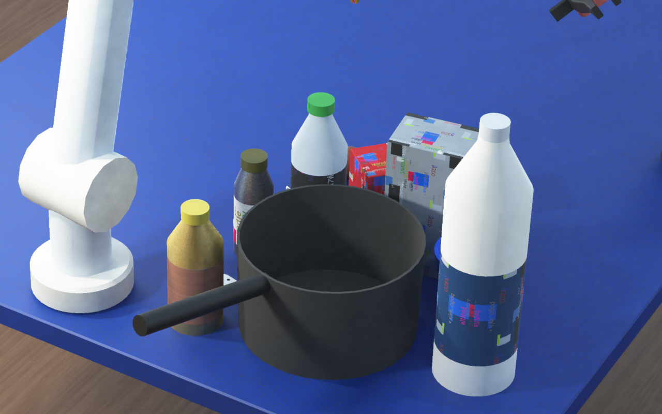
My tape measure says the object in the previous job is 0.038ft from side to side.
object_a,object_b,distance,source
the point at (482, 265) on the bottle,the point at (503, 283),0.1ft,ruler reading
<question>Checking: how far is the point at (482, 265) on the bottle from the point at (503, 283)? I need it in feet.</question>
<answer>0.1ft</answer>
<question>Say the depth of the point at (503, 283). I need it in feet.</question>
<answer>about 6.4ft</answer>
